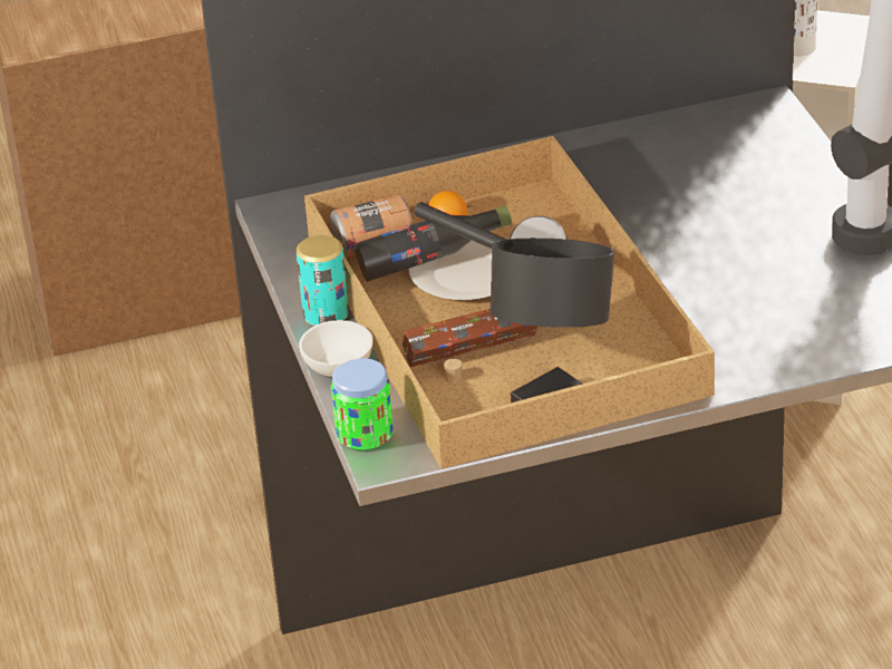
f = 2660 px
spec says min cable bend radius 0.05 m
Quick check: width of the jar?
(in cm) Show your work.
Depth ~ 357.7 cm
Opposite edges: (334, 406), (390, 401)
Apparent size = sqrt((390 - 334)**2 + (406 - 401)**2) = 56 px
Physical size = depth * apparent size / focal length = 357.7 * 56 / 2660 = 7.5 cm
